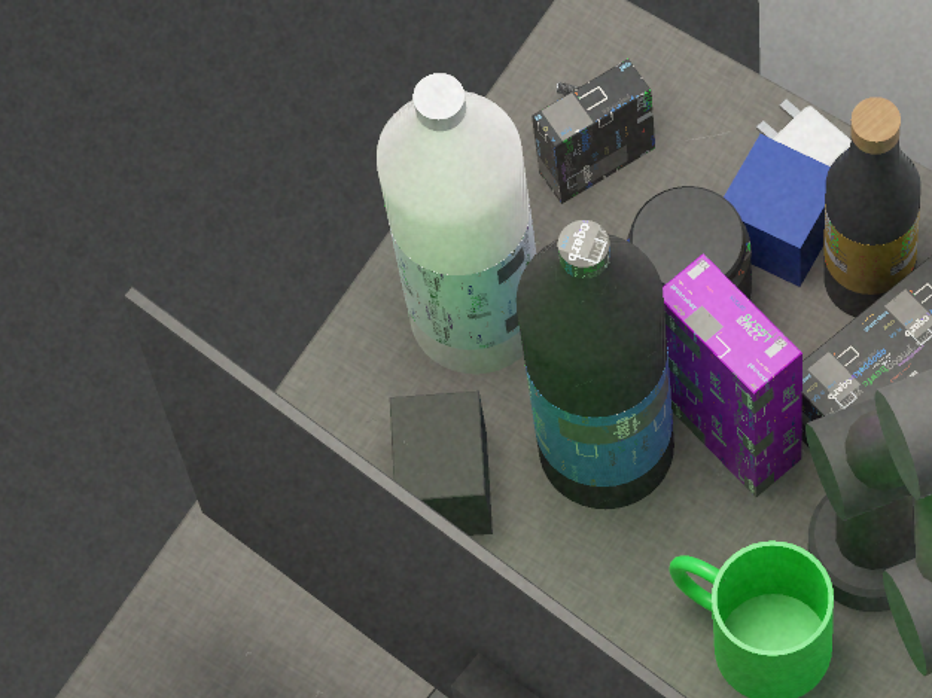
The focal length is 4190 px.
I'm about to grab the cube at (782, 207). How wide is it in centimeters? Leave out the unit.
7
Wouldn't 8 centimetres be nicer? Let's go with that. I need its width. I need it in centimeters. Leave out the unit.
7
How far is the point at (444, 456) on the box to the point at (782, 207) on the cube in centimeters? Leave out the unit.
28
